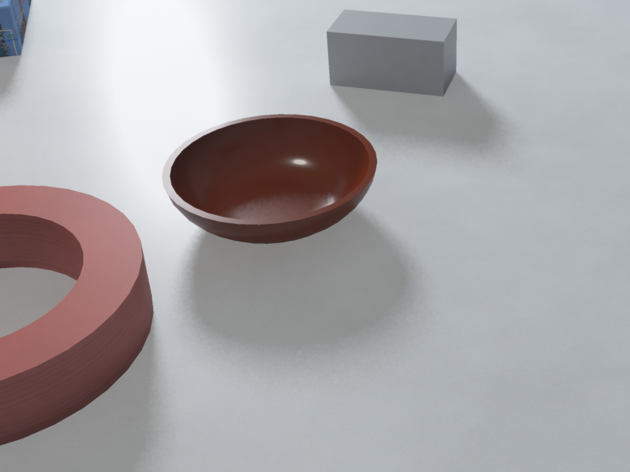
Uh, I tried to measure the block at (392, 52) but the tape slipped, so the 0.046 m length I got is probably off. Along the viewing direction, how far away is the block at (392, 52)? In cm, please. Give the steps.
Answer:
Actual size: about 6.2 cm
Endpoints: (327, 47), (455, 58)
Apparent size = sqrt((455 - 327)^2 + (58 - 47)^2) = 128 px
Focal length: about 1020 px
Depth = focal length * actual size / apparent size = 1020 * 6.2 / 128 = 49.4 cm
